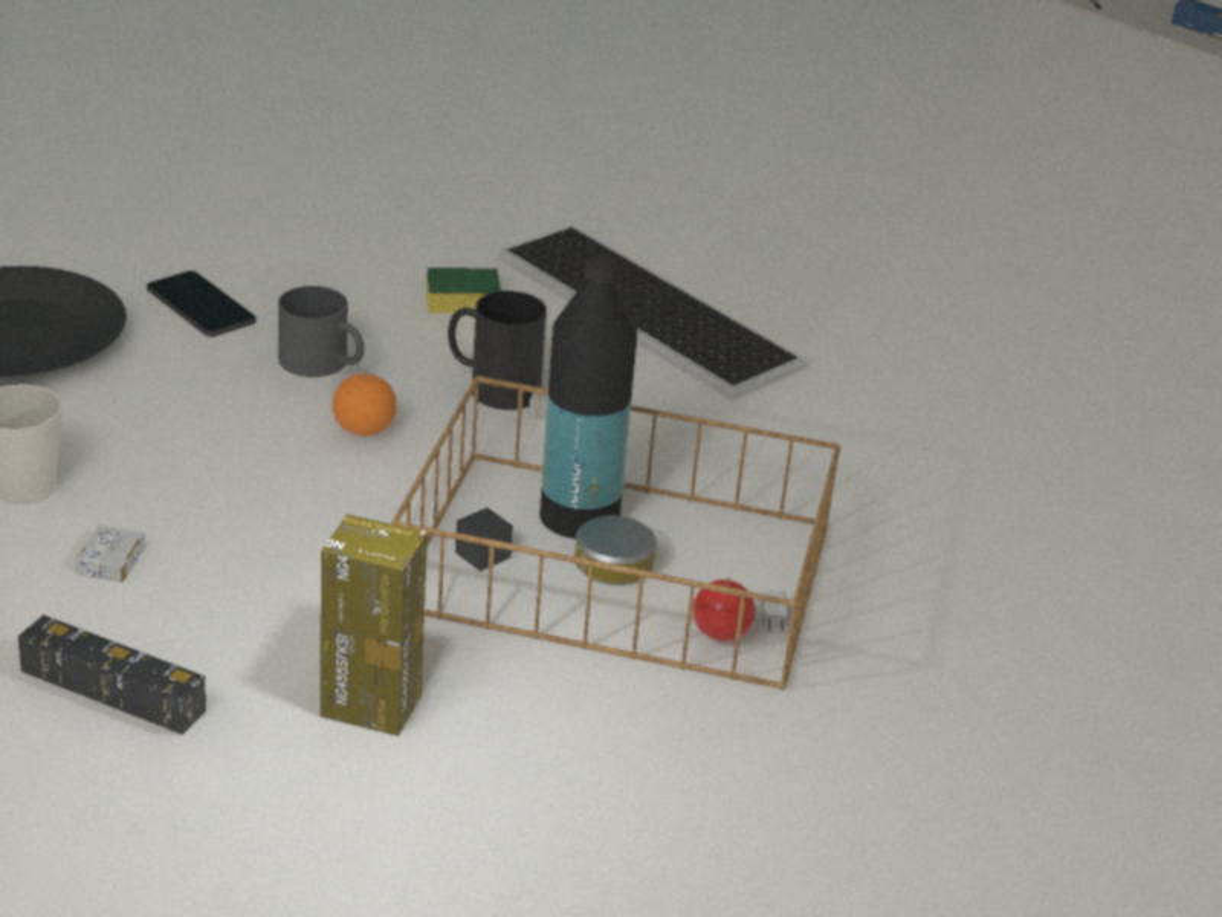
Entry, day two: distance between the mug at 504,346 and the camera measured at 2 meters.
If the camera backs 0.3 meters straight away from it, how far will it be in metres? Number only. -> 2.3
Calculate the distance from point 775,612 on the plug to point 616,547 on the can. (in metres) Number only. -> 0.15
